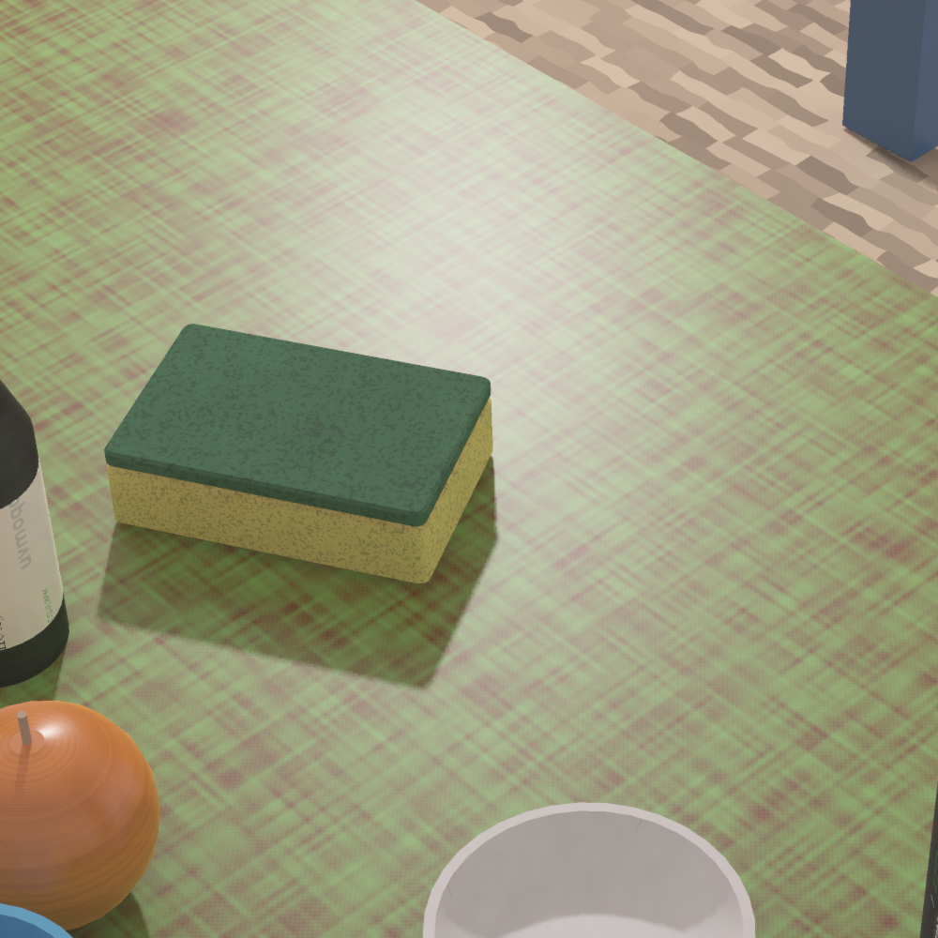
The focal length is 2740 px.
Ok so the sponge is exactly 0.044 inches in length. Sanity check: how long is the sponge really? I think there's been a mix-up: it looks like 4.3 inches, not 0.044 inches.
